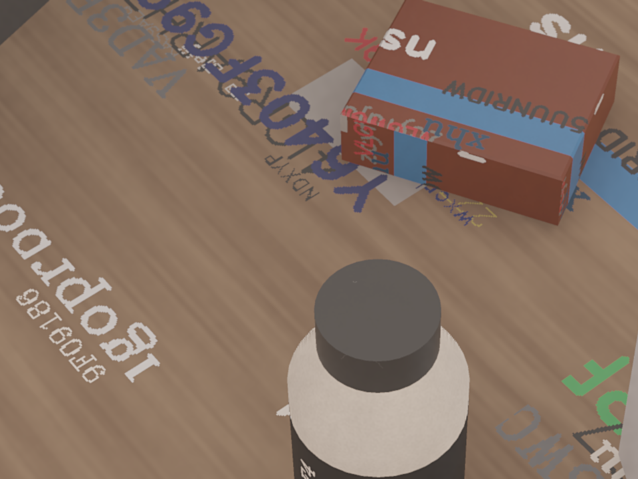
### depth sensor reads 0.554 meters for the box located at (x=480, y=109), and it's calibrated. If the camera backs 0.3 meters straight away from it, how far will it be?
0.854 meters

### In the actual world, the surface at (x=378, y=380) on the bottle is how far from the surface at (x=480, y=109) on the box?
0.147 meters

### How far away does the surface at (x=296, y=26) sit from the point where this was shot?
0.605 meters

